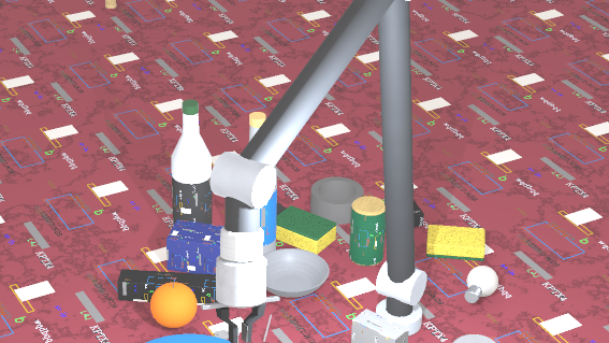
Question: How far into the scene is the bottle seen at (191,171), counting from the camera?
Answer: About 2.7 m.

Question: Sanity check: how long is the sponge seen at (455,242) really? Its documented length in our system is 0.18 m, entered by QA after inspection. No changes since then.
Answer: 0.18 m.

